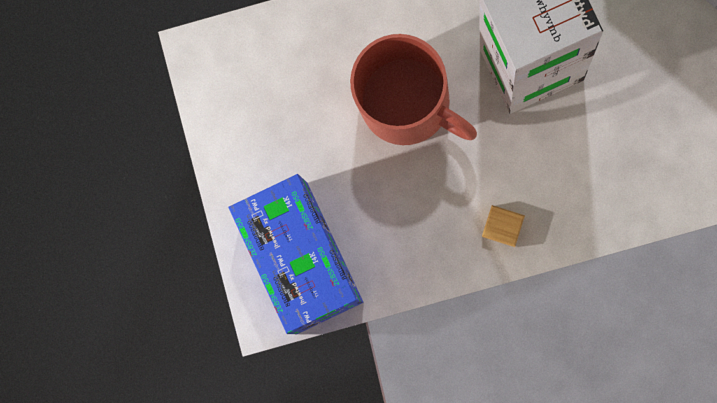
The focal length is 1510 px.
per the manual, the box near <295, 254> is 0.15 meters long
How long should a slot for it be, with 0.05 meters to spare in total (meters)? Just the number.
0.2
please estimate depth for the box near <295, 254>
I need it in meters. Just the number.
1.56
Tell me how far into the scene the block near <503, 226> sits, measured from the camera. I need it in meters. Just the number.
1.62
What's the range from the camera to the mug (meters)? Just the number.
1.66
